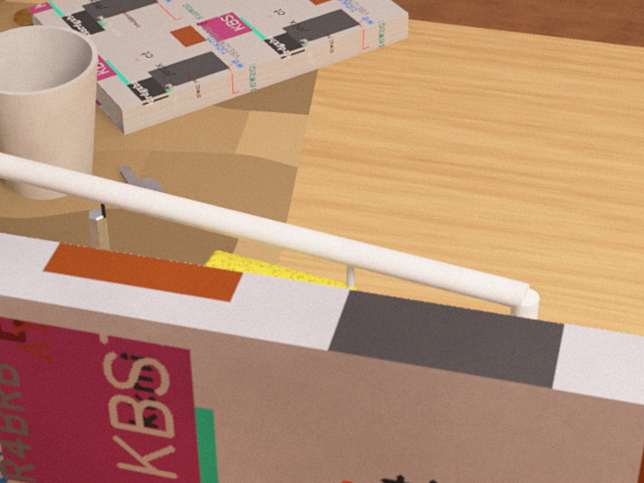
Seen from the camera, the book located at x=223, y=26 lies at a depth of 1009 mm.
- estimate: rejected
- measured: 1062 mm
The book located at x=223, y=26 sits 1062 mm from the camera.
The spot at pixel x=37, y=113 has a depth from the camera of 889 mm.
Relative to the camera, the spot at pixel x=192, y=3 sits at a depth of 1088 mm.
